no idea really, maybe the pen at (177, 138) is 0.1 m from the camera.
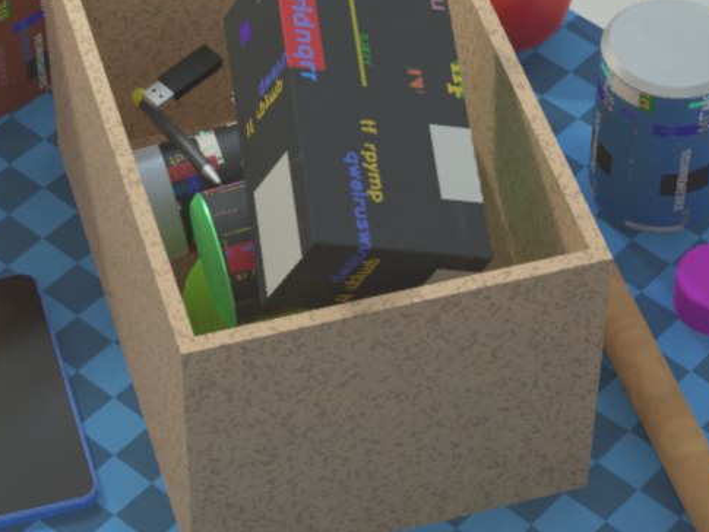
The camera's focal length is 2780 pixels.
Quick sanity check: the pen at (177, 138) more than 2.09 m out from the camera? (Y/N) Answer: N
